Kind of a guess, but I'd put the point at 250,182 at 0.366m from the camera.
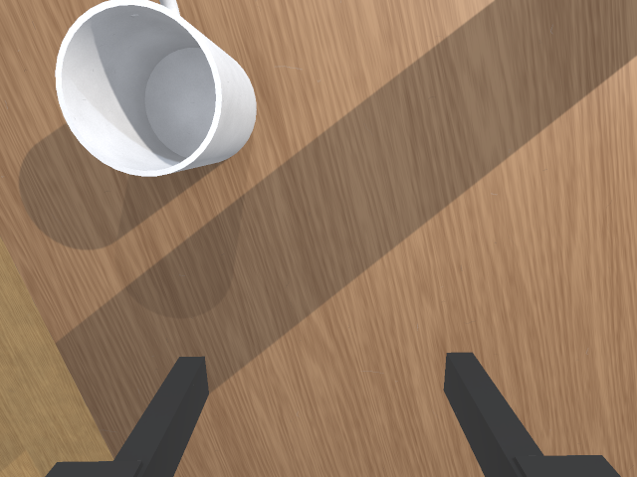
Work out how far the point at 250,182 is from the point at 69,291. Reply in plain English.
approx 0.184m

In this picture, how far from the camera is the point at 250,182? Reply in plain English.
0.291m from the camera.

